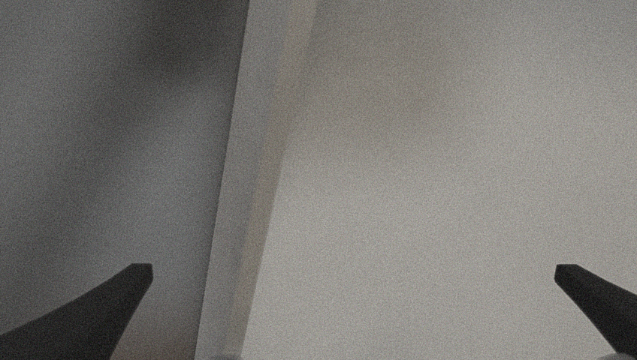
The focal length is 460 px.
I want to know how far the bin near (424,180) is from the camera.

approximately 0.167 m

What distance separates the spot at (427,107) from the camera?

approximately 0.154 m

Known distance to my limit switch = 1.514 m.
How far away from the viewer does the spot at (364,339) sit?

approximately 0.202 m

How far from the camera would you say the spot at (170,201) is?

approximately 0.16 m

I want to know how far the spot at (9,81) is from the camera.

approximately 0.133 m

